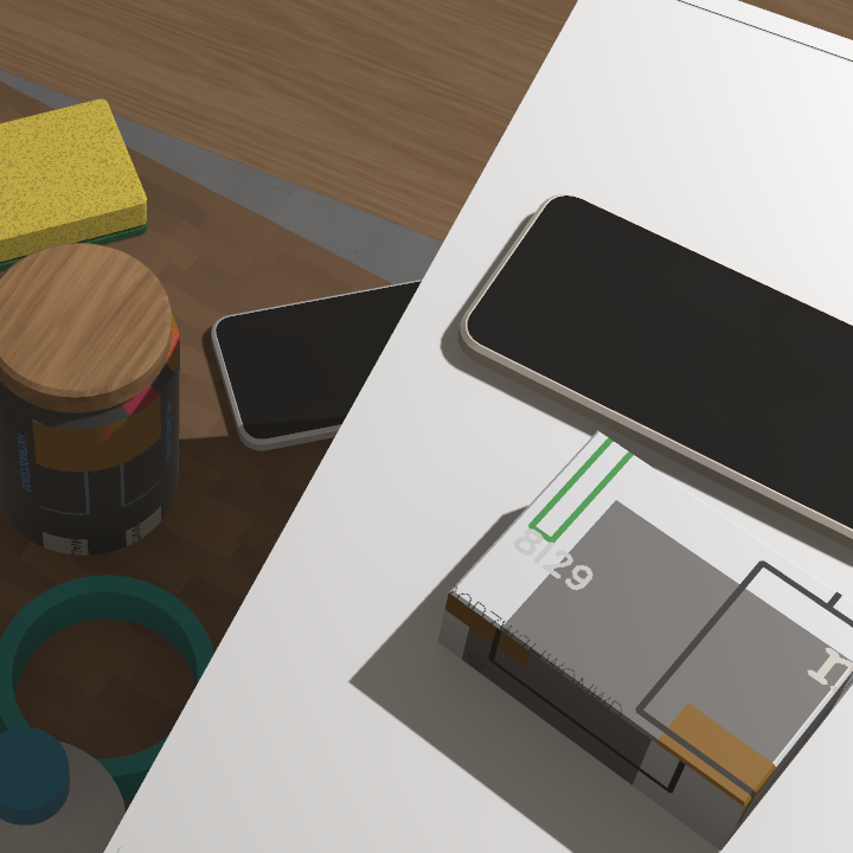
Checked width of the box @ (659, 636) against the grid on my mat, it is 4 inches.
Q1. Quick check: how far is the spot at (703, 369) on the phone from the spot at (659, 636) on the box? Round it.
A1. It comes to 5 inches.

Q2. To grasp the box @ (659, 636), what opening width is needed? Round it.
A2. 4 inches, as you mentioned.

